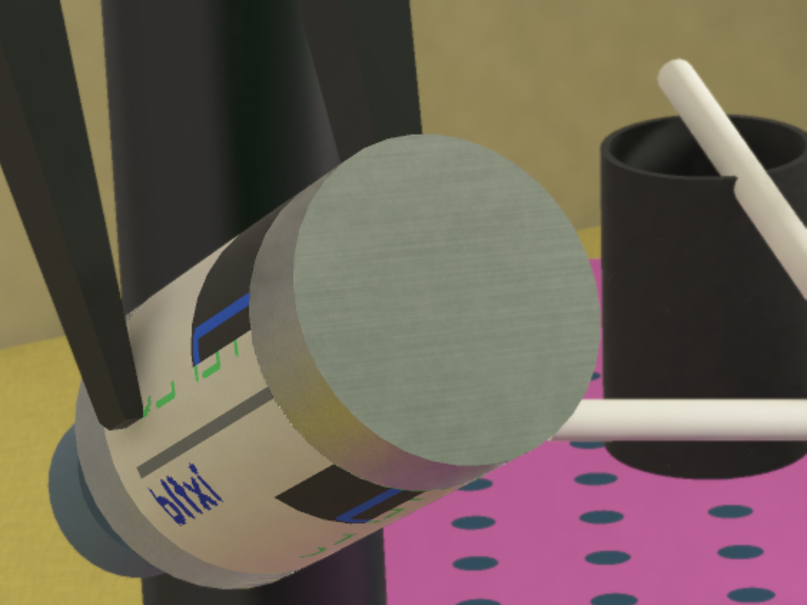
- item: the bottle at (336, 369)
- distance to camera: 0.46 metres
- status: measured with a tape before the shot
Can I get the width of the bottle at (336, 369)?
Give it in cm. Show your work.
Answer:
Distance from the camera ≈ 46.0 cm (your figure)
Opposite edges: (226, 243), (407, 514)
Size in pixels = √((407 - 226)² + (514 - 243)²) = 326 px
Focal length ≈ 4070 px
Physical size = distance from the camera × size in pixels / focal length = 46.0 × 326 / 4070 = 3.7 cm
